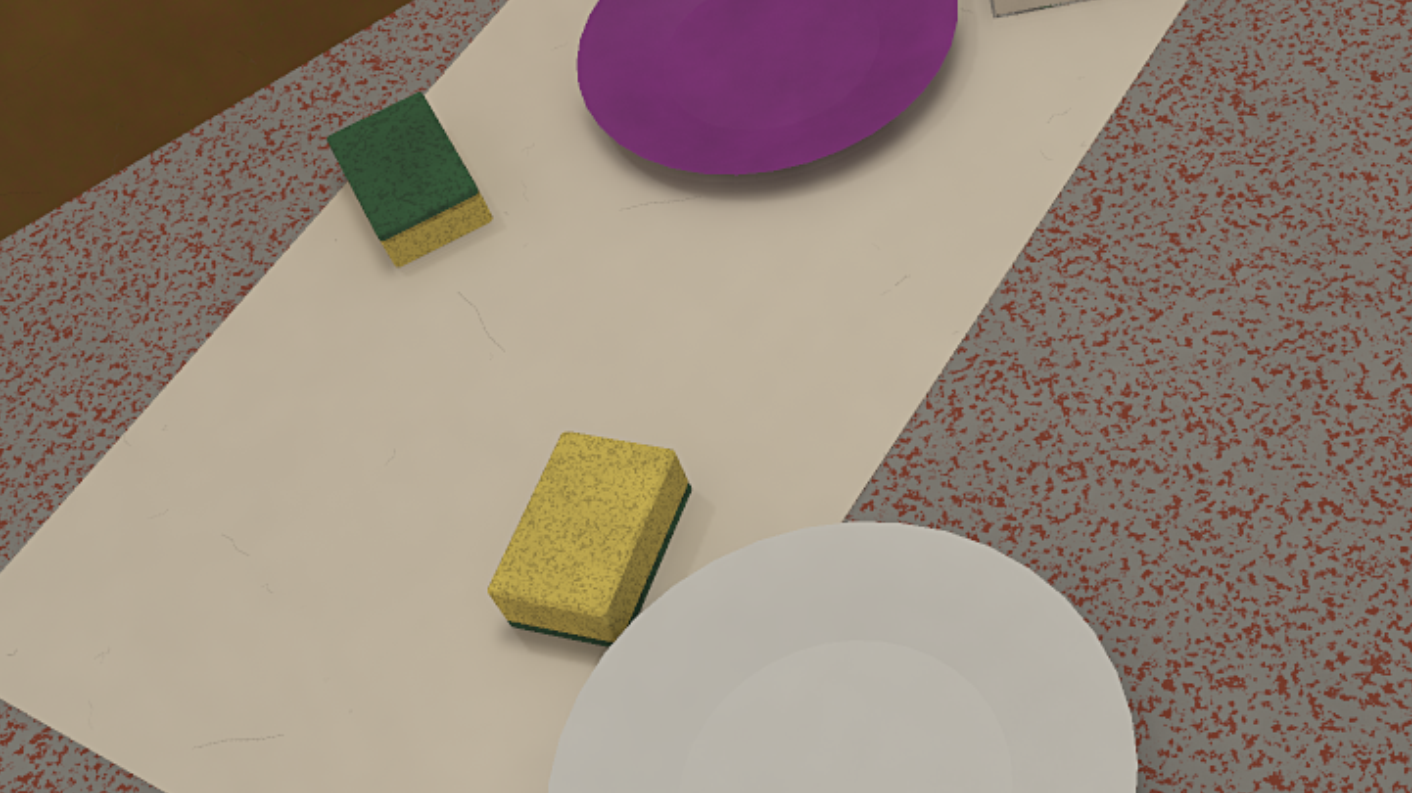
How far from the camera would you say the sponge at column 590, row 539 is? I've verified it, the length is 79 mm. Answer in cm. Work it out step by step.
Physical span ≈ 7.9 cm (as stated)
Opposite edges: (548, 632), (638, 443)
Span in the image = √((638 − 548)² + (632 − 443)²) = 209 px
Focal length ≈ 1800 px
Distance = focal length × physical span ÷ span in the image = 1800 × 7.9 ÷ 209 = 68.0 cm
